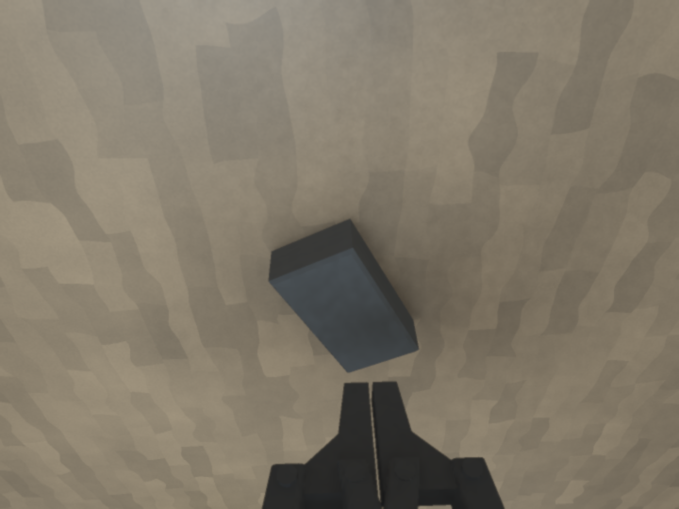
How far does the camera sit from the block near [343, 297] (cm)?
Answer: 16.1 centimeters, roughly.
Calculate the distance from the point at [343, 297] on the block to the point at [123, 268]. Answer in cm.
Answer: I'd say 7.9 centimeters.
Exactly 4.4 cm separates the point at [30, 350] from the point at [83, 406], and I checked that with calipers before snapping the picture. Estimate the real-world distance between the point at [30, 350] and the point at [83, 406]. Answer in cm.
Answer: No need to estimate: it's 4.4 centimeters.
